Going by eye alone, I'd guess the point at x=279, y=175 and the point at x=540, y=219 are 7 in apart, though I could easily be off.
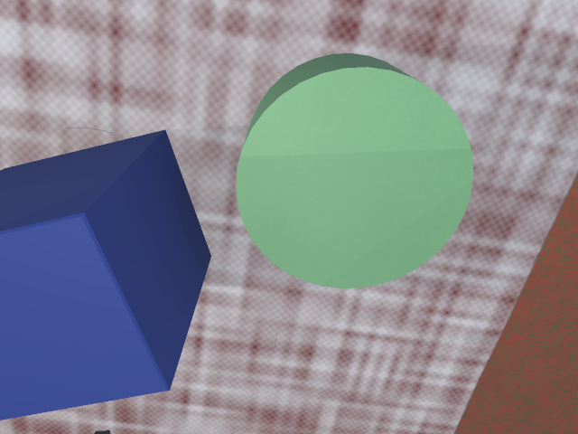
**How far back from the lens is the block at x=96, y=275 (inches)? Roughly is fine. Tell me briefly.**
3 in, roughly.

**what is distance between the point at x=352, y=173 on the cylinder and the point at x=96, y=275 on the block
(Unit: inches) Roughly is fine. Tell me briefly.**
2 in

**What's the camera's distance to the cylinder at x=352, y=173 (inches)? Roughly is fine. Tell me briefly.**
Close to 4 in.

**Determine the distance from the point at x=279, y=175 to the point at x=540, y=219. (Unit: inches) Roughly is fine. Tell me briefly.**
The distance is about 3 in.

